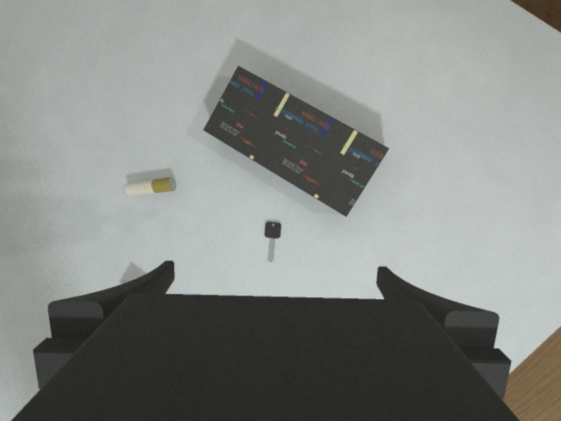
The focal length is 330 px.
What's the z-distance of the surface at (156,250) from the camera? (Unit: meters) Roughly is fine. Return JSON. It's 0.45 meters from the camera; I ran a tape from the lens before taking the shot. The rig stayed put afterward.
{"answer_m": 0.45}
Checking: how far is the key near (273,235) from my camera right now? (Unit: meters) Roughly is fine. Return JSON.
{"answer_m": 0.41}
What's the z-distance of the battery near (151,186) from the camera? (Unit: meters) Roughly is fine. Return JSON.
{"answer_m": 0.43}
